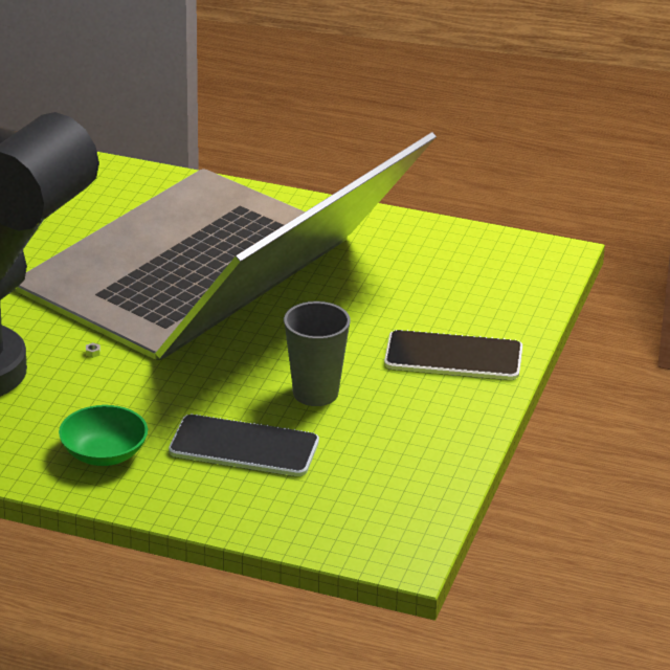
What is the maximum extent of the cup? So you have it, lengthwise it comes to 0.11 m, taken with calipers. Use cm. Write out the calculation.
Actual span = 11.0 cm (from the question)
No estimate is needed, so the answer is 11.0 cm.
